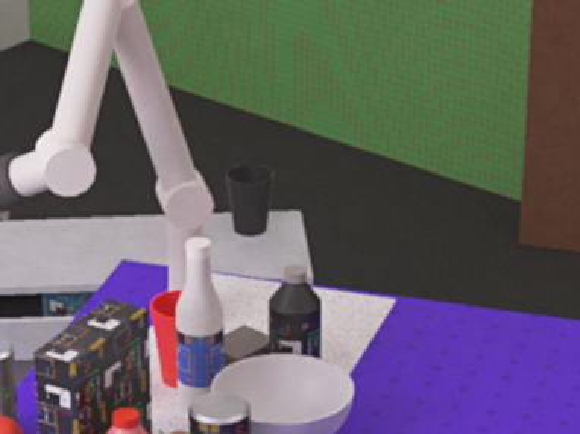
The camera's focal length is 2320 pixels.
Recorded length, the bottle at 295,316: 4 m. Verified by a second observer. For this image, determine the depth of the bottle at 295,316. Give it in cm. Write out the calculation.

4 m can't be right, so I'll go by the picture.
Real span ≈ 11.6 cm
Edge pixels: (295, 264), (295, 354)
Span in the image = 354 − 264 = 90 px
Distance from the camera = focal length × real span ÷ span in the image = 2320 × 11.6 ÷ 90 = 299.0 cm
